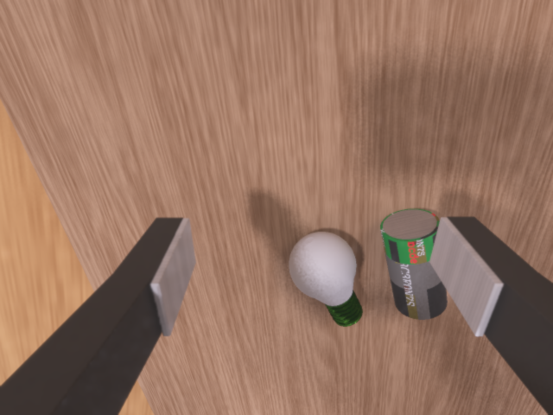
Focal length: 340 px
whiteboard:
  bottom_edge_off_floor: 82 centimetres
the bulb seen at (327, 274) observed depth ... 15.2 centimetres
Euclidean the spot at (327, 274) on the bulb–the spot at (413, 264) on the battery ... 3.9 centimetres
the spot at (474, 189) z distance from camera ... 16.3 centimetres
